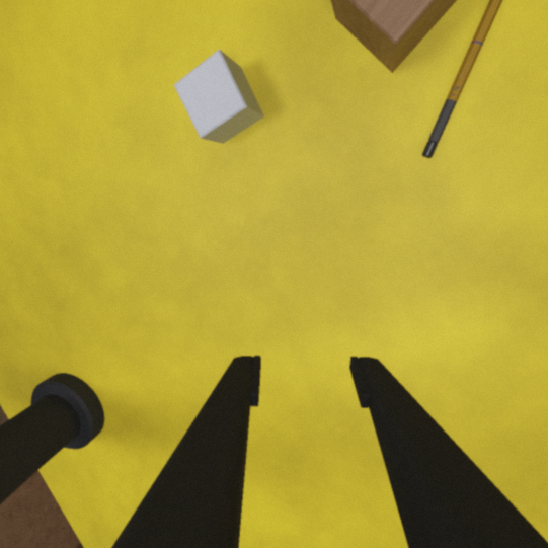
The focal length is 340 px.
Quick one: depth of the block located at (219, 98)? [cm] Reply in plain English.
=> Looks like 22.3 cm.
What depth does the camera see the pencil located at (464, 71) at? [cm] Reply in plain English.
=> I'd estimate 20.9 cm.
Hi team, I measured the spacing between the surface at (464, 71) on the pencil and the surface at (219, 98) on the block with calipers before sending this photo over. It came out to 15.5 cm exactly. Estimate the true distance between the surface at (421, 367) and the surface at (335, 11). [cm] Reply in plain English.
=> It comes to 26 cm.
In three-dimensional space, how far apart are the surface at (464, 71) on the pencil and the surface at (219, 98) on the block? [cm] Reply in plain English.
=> The answer is 15.5 cm.
